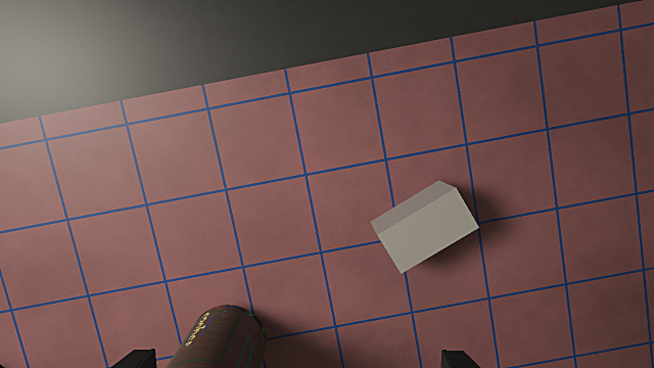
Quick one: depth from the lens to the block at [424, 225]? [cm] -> ~25.3 cm.
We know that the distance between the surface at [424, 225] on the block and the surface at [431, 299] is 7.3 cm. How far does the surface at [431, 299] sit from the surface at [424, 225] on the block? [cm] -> 7.3 cm.
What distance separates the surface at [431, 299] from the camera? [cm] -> ~29.6 cm.
